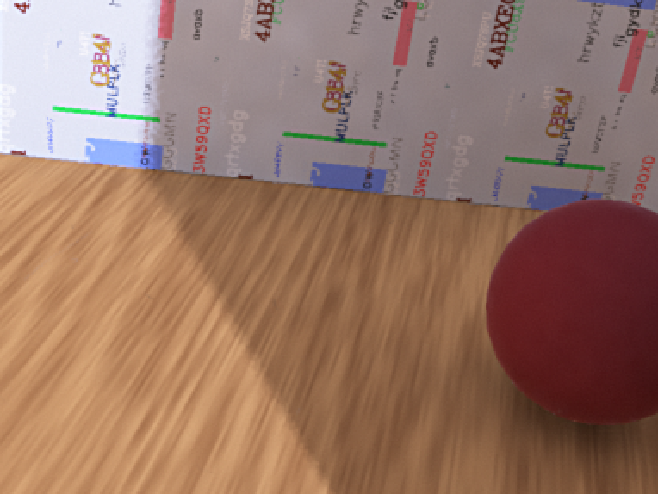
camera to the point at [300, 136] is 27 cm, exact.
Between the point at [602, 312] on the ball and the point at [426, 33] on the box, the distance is 10.4 cm.
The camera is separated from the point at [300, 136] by 27 cm.
